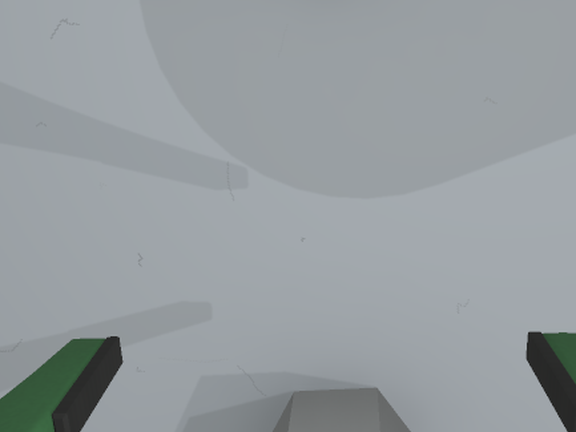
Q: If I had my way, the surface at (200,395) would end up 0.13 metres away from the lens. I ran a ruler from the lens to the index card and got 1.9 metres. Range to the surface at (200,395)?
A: 0.16 metres
